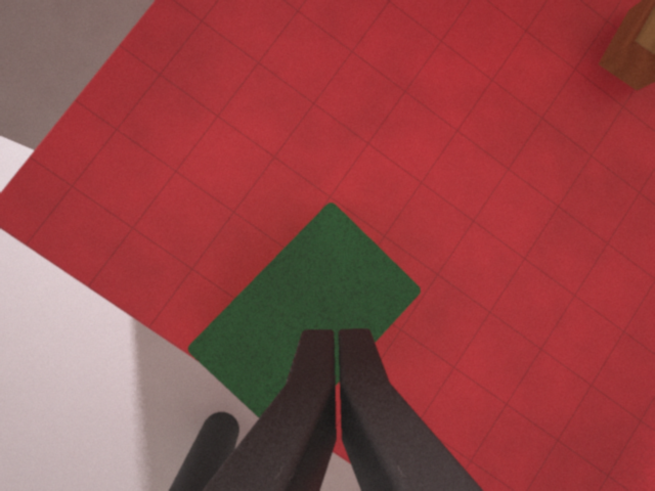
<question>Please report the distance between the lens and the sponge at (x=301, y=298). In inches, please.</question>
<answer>7 inches</answer>
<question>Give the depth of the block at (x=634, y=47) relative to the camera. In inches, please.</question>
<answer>9 inches</answer>
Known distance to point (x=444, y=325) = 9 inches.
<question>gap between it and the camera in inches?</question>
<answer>9 inches</answer>
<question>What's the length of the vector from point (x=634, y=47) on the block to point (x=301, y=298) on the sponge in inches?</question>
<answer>9 inches</answer>
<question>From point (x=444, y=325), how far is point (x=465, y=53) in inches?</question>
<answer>6 inches</answer>
